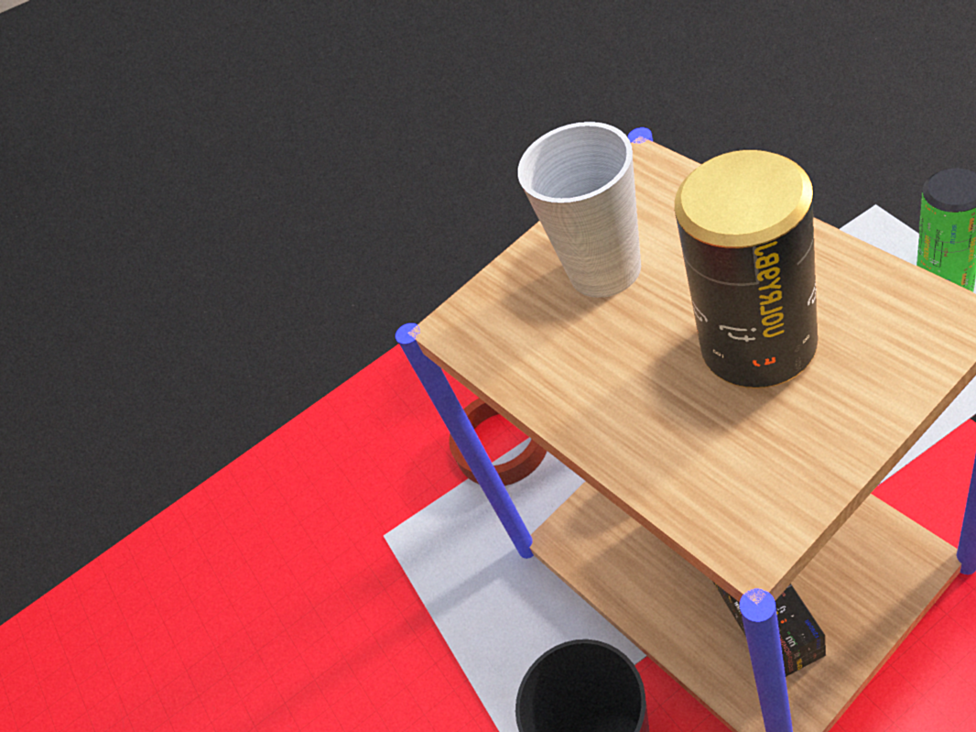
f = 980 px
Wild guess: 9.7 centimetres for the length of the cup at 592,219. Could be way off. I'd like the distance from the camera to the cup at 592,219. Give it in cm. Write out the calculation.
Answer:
Physical span ≈ 10.3 cm
Opposite edges: (572, 125), (585, 294)
Apparent span = √((585 − 572)² + (294 − 125)²) = 169 px
Depth = focal length × physical span / apparent span = 980 × 10.3 / 169 = 59.7 cm
